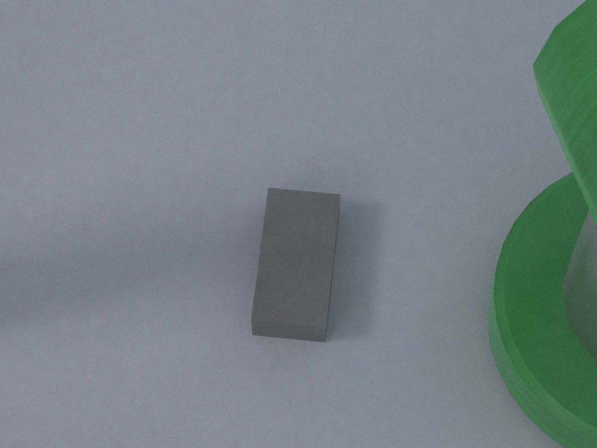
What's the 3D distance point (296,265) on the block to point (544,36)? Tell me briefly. 18.3cm or so.
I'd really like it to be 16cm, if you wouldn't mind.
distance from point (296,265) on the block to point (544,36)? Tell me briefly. My estimate is 18.3cm.
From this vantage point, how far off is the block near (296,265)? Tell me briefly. About 67cm from the camera.
